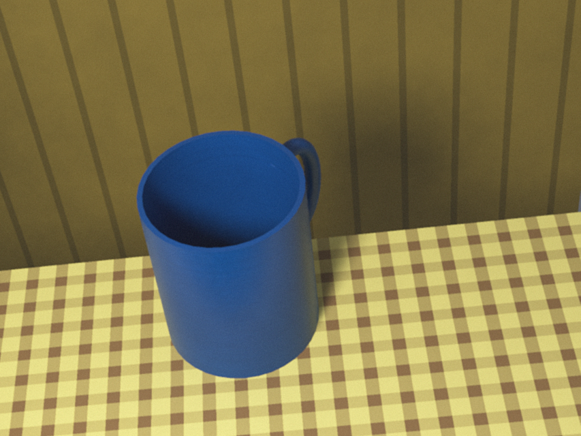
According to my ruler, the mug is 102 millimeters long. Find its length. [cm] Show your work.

Actual span ~ 10.2 cm (as stated)
So the length is 10.2 cm.
